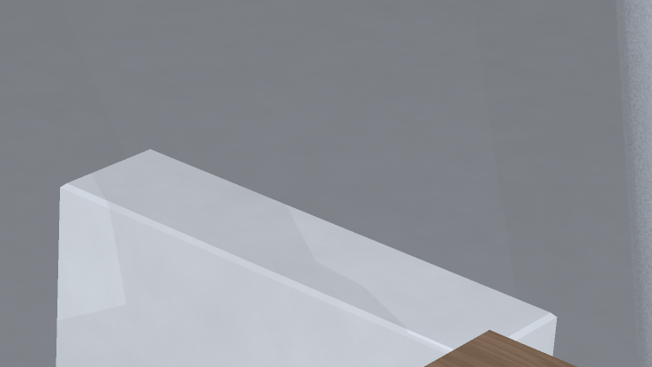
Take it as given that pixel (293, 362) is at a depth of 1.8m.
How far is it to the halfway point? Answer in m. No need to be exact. 0.9m.
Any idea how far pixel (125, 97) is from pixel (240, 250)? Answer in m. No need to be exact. 1.3m.
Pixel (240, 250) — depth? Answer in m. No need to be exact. 1.8m.
